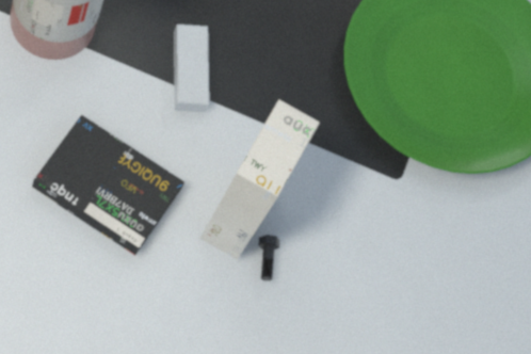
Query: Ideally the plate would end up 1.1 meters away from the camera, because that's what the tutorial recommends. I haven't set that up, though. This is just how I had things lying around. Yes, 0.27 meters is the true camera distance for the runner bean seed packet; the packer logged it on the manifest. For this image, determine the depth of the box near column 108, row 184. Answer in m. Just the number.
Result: 1.59
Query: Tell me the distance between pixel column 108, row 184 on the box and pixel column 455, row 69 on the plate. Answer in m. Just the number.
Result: 0.4
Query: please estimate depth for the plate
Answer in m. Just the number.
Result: 1.7
